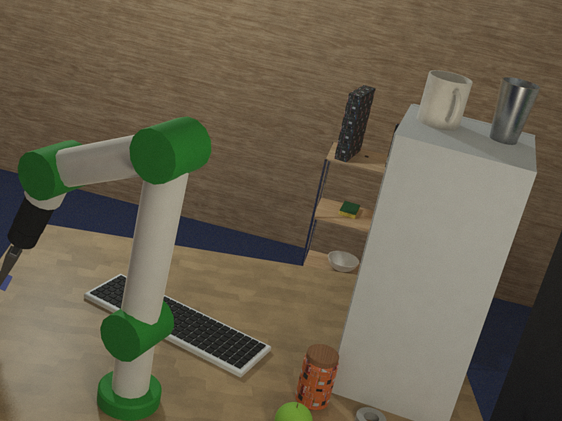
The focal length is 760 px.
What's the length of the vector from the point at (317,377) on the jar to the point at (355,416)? 0.13m
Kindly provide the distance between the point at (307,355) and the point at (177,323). 0.34m
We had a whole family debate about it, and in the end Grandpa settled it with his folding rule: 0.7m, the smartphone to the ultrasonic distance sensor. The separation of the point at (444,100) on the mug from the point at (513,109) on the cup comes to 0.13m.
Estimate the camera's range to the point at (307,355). 1.56m
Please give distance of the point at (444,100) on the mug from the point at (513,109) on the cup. 0.13m
